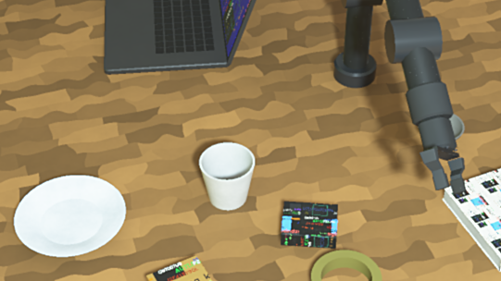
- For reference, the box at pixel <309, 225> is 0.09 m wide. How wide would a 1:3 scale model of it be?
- 0.03 m
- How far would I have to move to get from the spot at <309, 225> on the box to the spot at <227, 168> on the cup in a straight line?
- 0.19 m
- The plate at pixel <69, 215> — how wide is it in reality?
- 0.18 m
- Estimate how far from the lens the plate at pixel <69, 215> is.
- 1.72 m
